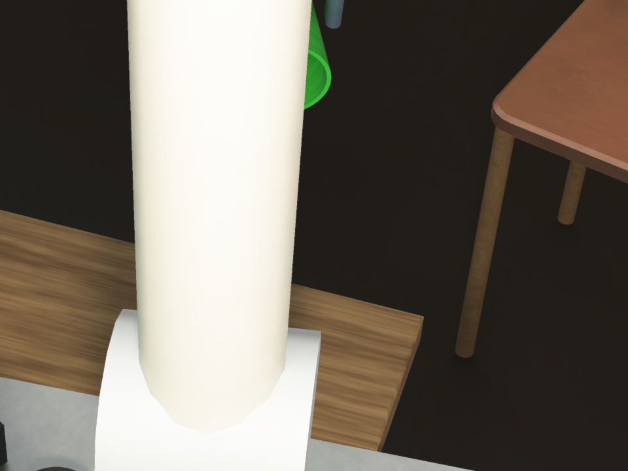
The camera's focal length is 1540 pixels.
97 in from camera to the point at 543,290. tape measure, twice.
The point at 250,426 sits 34.1 in from the camera.
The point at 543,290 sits 97 in from the camera.
